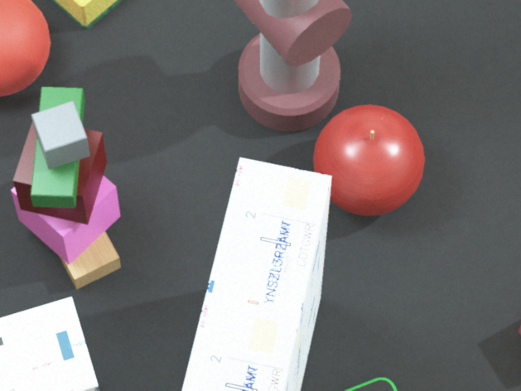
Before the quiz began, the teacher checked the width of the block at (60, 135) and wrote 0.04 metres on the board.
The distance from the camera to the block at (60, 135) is 1.68 metres.
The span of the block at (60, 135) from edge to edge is 0.04 metres.
